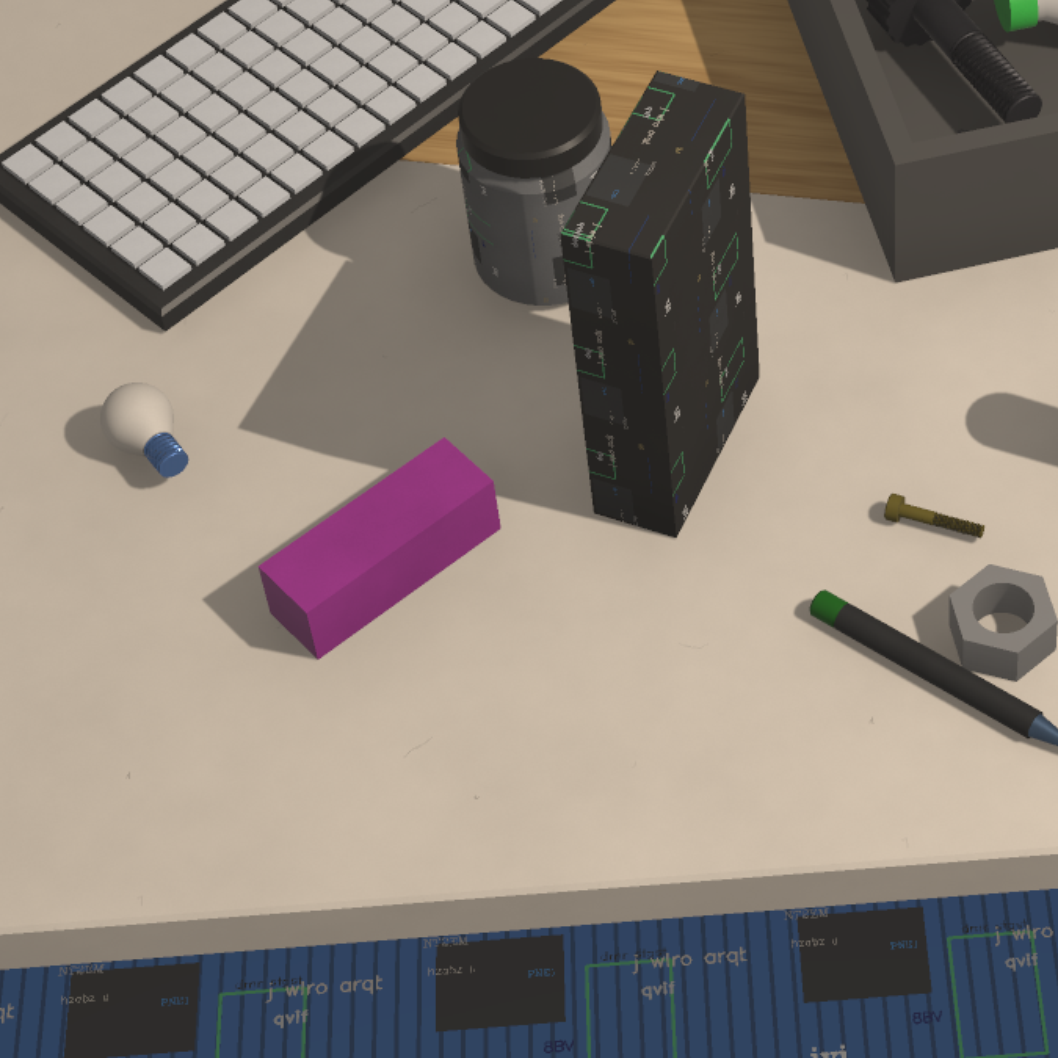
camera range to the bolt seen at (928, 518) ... 1.29 m
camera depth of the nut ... 1.26 m
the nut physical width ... 0.04 m
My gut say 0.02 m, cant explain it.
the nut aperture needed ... 0.04 m
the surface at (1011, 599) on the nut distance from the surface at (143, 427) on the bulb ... 0.37 m
